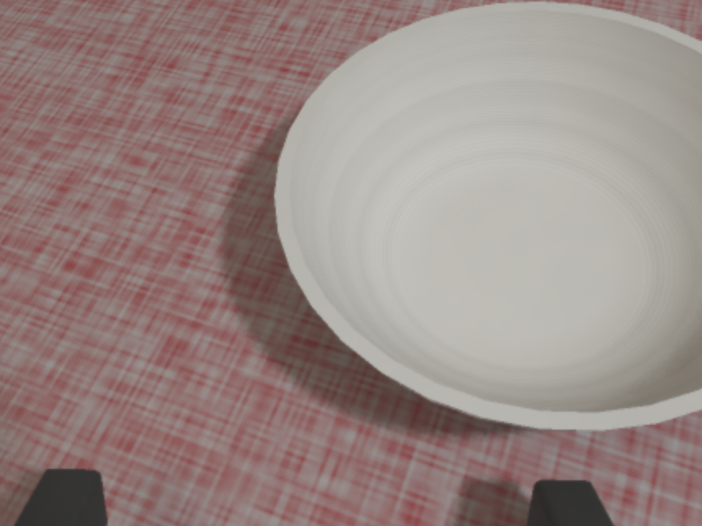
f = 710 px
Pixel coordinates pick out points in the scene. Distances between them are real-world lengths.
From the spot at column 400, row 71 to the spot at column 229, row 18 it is 7.7 centimeters.
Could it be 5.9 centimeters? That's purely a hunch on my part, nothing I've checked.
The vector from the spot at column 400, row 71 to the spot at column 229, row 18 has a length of 7.7 centimeters.
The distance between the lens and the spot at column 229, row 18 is 21.9 centimeters.
